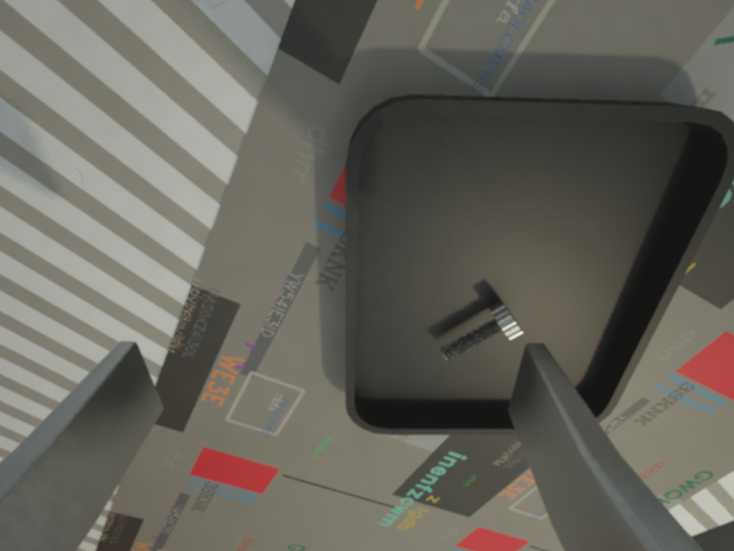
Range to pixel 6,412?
0.178 meters
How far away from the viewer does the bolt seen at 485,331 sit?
0.144 meters
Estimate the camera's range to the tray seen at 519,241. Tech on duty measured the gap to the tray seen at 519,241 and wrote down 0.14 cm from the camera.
It looks closer to 0.135 meters, so I'd double-check that 0.14 cm.
